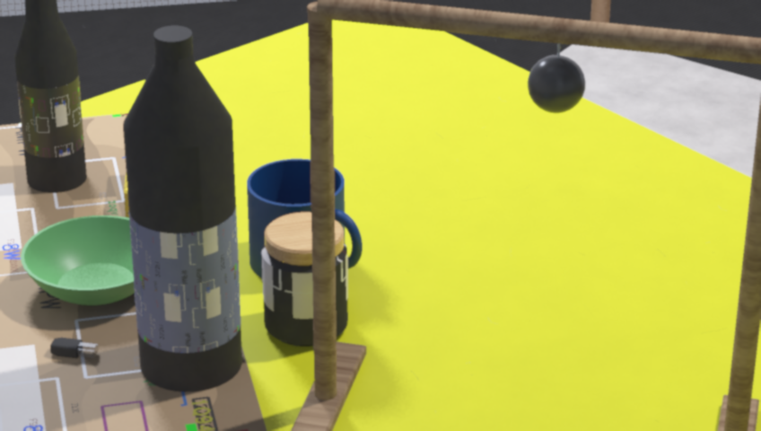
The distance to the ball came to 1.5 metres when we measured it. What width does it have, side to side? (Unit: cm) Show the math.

Depth = 150.0 cm (from the question)
Opposite edges: (536, 63), (576, 103)
Size in the image = sqrt((576 - 536)^2 + (103 - 63)^2) = 57 px
Focal length ≈ 1980 px
True size = depth * size in the image / focal length = 150.0 * 57 / 1980 = 4.3 cm
